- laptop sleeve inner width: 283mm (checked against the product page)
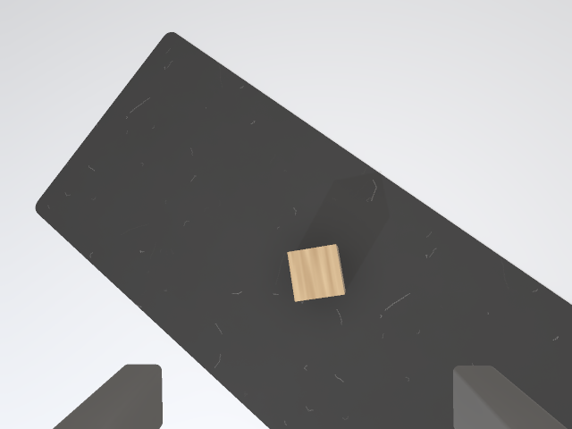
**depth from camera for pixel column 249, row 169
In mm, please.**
approx. 383 millimetres

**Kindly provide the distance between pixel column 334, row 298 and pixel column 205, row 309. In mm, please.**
approx. 125 millimetres

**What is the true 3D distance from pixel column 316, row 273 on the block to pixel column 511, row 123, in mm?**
approx. 222 millimetres

